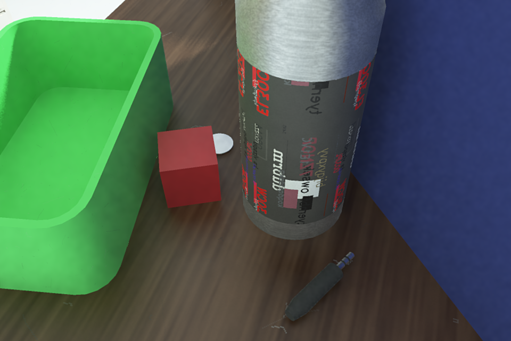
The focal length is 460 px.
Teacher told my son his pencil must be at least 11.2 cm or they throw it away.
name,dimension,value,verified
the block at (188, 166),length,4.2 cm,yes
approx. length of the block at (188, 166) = 4.2 cm
